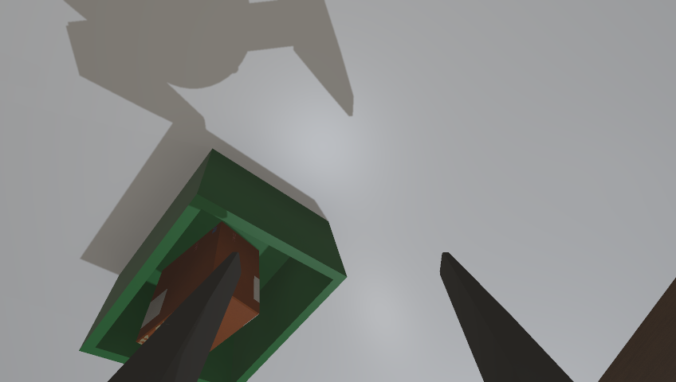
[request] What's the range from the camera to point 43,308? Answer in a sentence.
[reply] Point 43,308 sits about 27.1 cm away.
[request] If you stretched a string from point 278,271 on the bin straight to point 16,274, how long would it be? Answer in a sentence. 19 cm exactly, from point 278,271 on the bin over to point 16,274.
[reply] It comes to 19 cm.
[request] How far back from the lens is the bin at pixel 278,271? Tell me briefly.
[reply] 29.3 cm from the camera.
